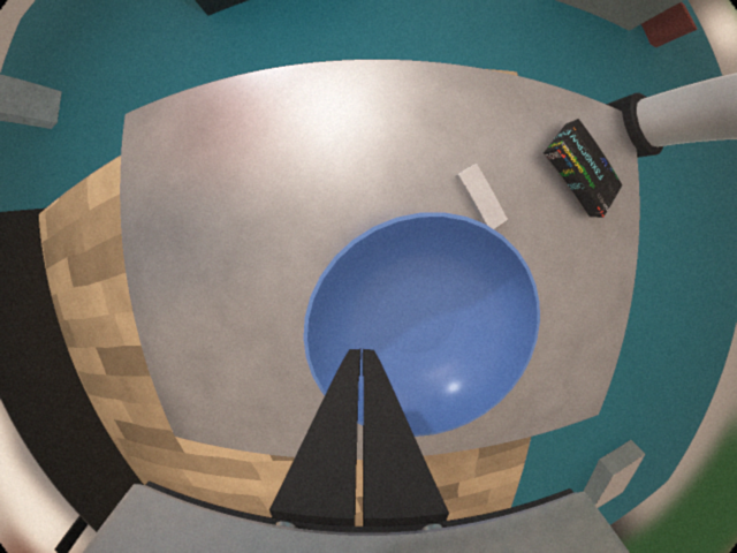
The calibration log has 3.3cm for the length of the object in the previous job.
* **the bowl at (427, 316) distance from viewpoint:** 26.4cm.
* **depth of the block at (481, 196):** 23.5cm.
